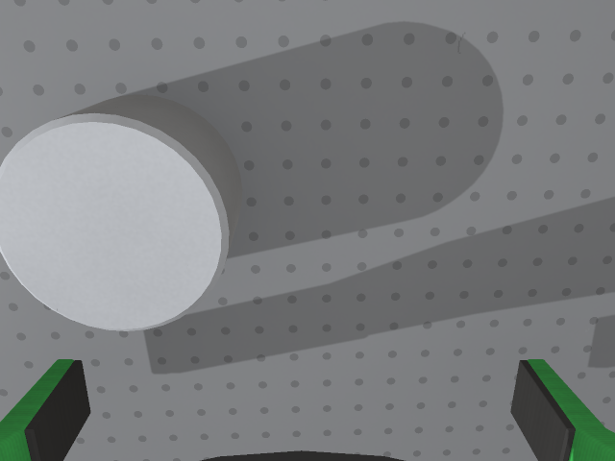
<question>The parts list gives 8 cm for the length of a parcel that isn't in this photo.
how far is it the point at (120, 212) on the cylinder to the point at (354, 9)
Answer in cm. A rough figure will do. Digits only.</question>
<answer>6</answer>
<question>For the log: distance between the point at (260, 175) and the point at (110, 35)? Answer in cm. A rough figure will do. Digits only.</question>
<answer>4</answer>
